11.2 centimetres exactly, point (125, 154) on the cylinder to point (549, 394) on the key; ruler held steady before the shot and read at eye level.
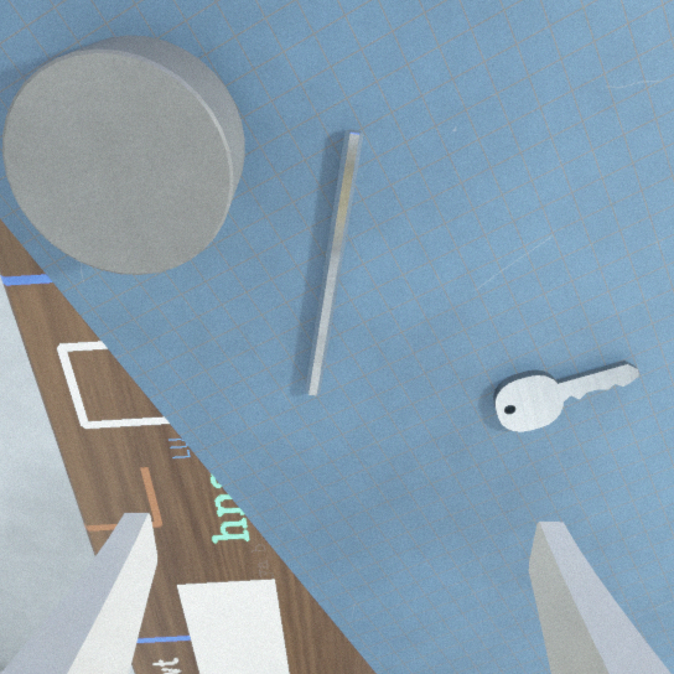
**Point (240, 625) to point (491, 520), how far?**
8.5 centimetres

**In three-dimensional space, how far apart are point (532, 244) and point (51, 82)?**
10.1 centimetres

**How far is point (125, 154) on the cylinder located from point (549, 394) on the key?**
11.2 centimetres

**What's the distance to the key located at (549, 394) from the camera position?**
16.7 centimetres

